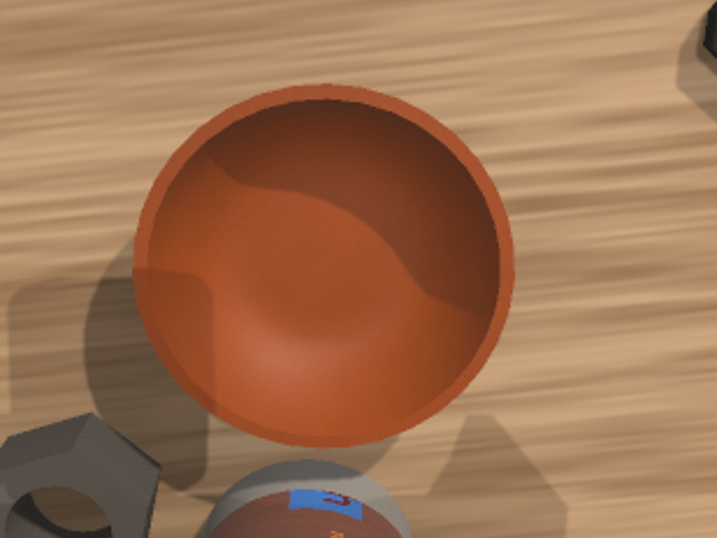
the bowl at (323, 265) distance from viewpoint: 9 inches.
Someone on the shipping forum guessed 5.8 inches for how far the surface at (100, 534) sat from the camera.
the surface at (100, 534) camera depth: 9.8 inches.
